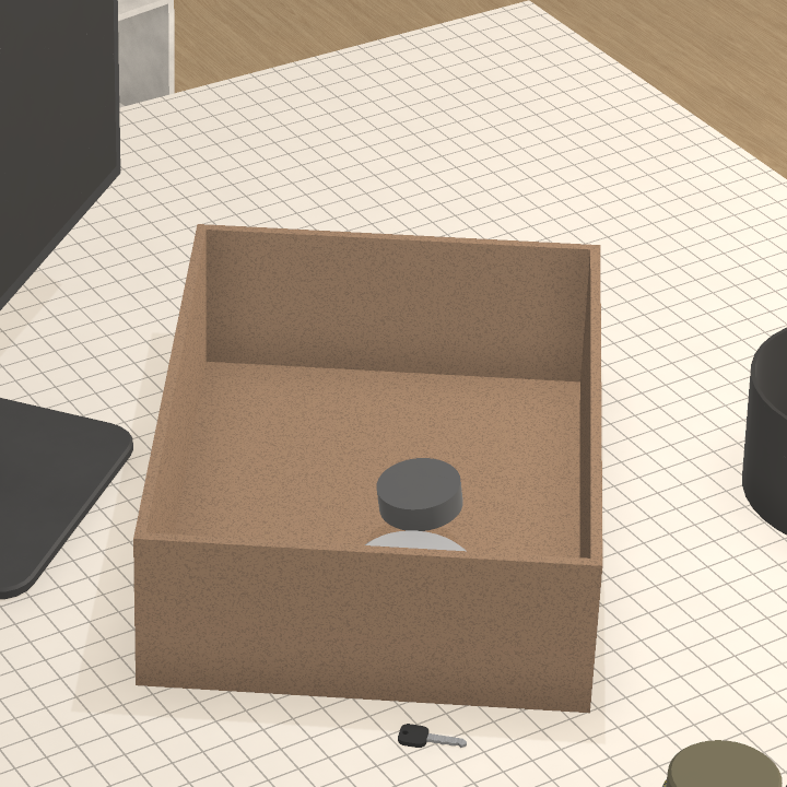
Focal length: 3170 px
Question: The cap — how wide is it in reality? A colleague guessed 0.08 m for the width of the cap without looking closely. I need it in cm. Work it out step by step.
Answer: Depth ≈ 218.4 cm
Edges: (378, 499), (461, 490)
Apparent size = sqrt((461 - 378)^2 + (499 - 490)^2) = 83 px
True size = depth * apparent size / focal length = 218.4 * 83 / 3170 = 5.7 cm
